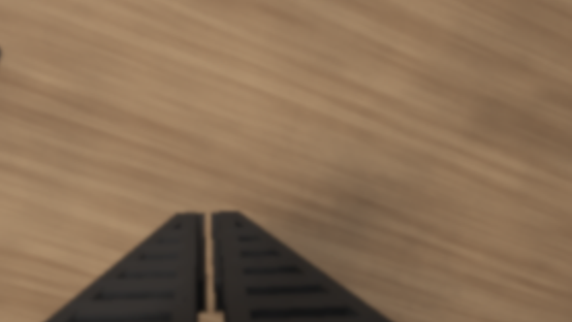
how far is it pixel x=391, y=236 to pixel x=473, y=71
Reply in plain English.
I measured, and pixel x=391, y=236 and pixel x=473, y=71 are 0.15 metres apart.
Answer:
0.15 metres, going by the figure you gave.
